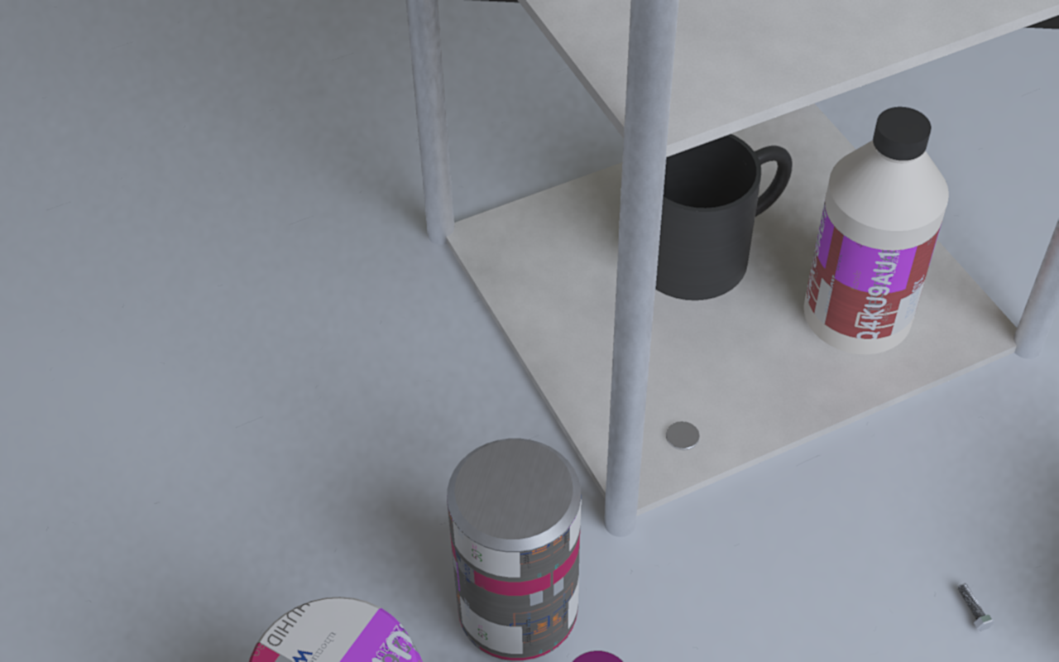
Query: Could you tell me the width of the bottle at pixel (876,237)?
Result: 66 millimetres
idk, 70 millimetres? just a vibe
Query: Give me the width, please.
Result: 66 millimetres
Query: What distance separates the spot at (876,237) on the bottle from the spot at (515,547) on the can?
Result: 289 millimetres
